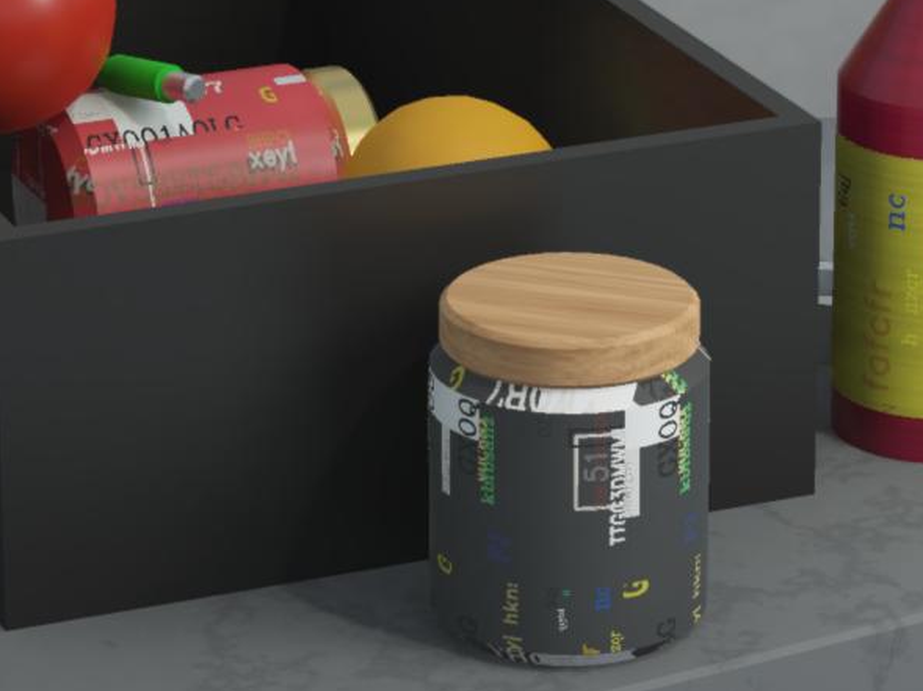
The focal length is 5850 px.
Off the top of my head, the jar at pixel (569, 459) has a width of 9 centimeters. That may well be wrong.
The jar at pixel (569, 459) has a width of 8 centimeters.
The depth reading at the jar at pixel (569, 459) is 164 centimeters.
